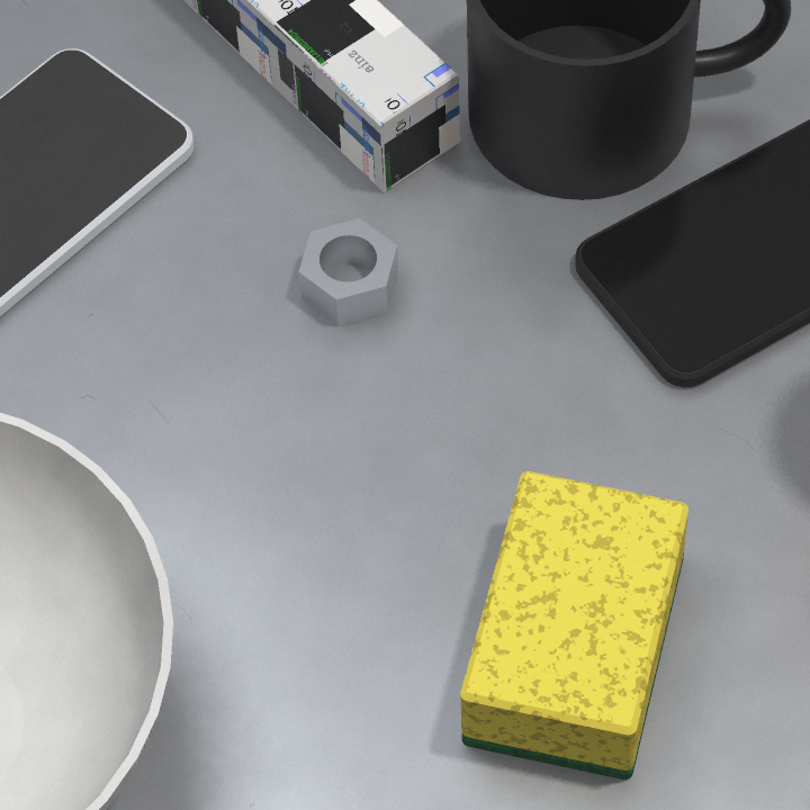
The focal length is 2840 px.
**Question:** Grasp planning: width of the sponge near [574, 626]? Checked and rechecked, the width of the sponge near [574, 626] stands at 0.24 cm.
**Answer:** I think there's been a mix-up: it looks like 6 cm, not 0.24 cm.

